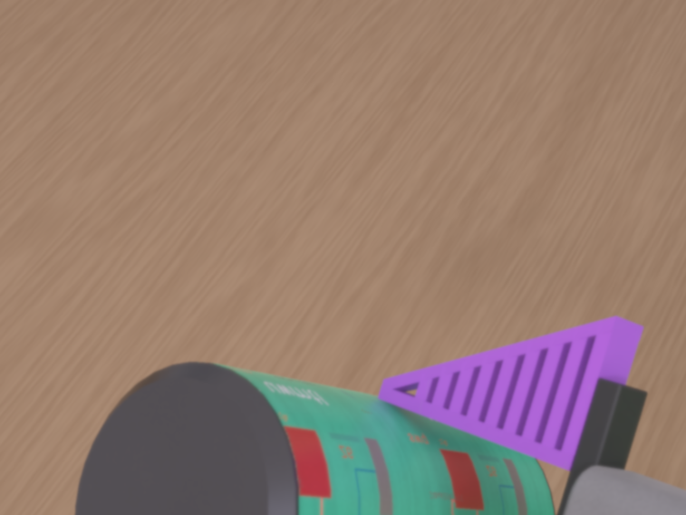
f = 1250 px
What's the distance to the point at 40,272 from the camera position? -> 188.3 centimetres or so.
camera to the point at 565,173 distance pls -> I'd estimate 194.4 centimetres.
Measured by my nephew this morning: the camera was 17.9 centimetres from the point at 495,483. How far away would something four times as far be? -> Going by the figure you gave, it's 71.6 centimetres.
